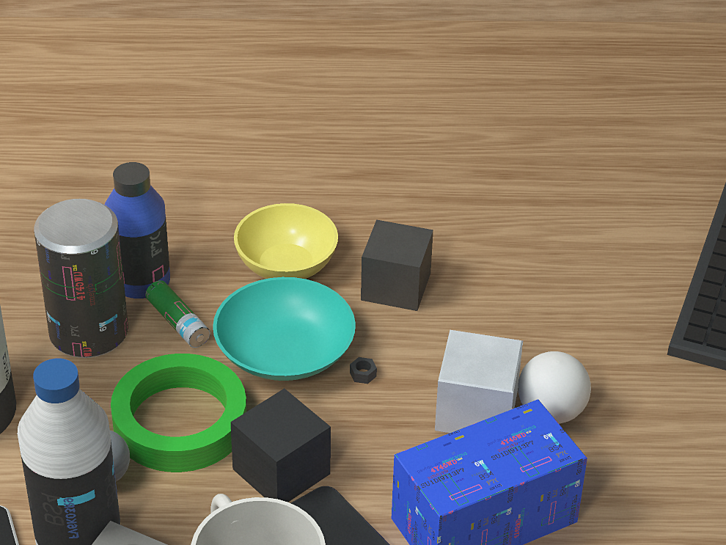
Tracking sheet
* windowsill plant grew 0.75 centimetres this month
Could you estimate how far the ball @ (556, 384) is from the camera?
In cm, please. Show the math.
Real size ≈ 5.5 cm
Endpoints: (524, 368), (588, 401)
Apparent size = √((588 - 524)² + (401 - 368)²) = 72 px
Focal length ≈ 1730 px
Distance = focal length · real size / apparent size = 1730 · 5.5 / 72 = 132.2 cm
